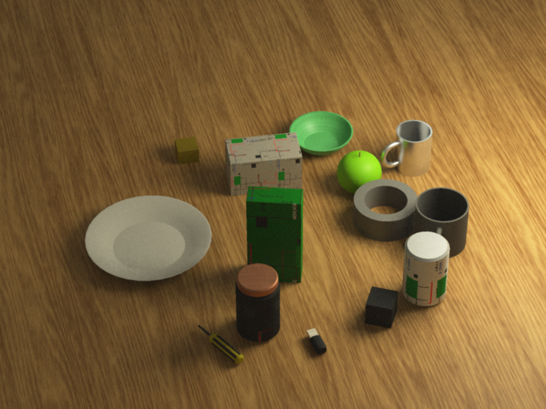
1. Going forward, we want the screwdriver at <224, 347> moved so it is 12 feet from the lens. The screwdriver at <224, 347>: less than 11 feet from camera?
Yes.
